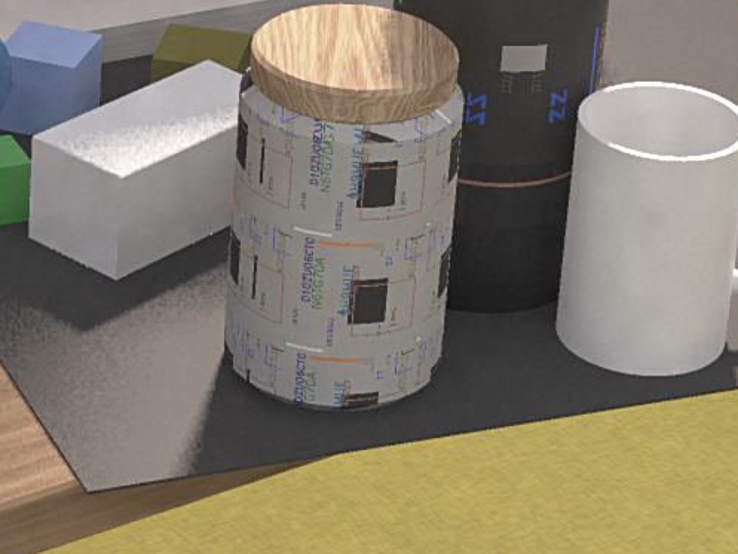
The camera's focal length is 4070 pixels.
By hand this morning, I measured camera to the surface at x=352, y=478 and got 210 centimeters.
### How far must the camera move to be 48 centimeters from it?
162 centimeters

